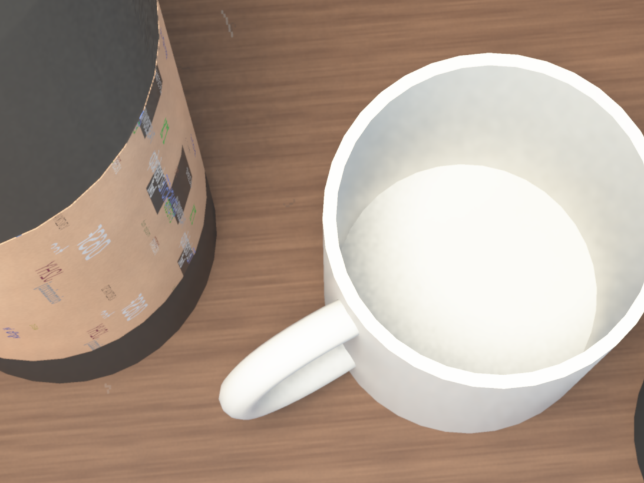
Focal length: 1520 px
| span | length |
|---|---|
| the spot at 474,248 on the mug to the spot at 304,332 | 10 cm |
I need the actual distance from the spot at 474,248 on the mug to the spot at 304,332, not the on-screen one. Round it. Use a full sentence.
Going straight from the spot at 474,248 on the mug to the spot at 304,332 covers 10 cm.
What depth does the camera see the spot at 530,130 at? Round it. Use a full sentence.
The distance from the camera to the spot at 530,130 is 43 cm.
